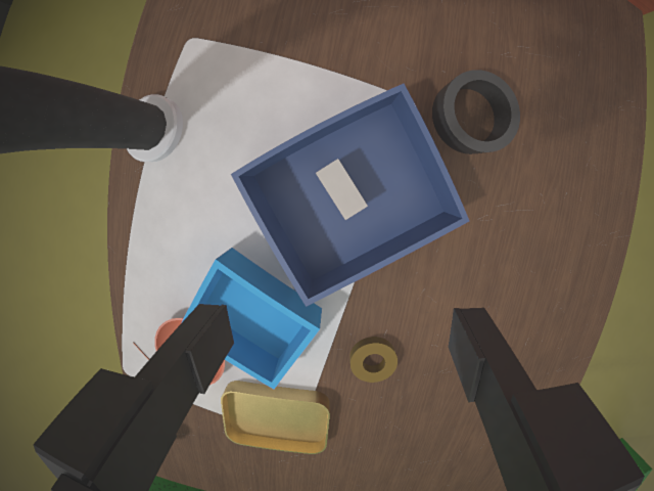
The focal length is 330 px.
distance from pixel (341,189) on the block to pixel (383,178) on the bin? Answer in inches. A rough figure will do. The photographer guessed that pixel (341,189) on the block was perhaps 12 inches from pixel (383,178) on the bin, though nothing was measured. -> 3 inches.
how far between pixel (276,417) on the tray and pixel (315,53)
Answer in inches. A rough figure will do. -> 21 inches.
